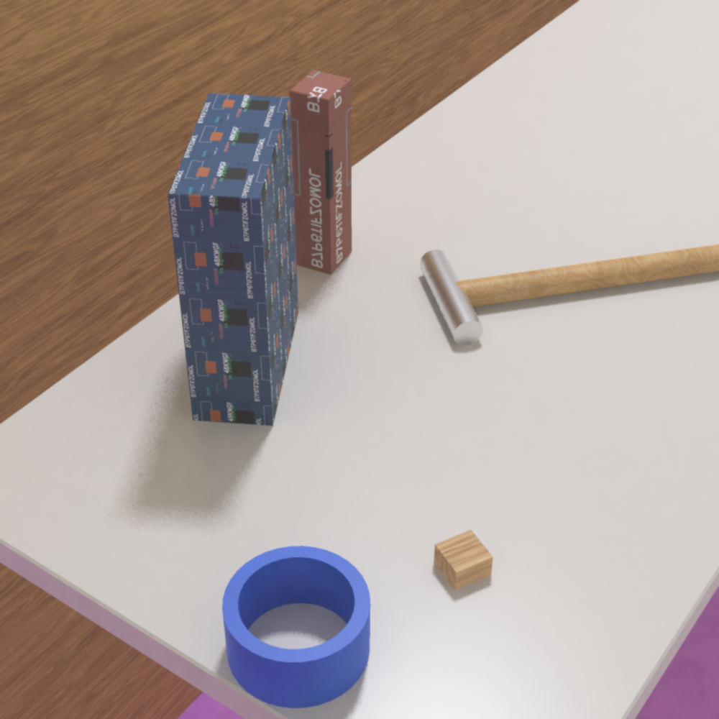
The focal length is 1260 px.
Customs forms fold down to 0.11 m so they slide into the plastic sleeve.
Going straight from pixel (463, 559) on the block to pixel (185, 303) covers 0.28 m.
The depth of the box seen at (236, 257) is 0.917 m.
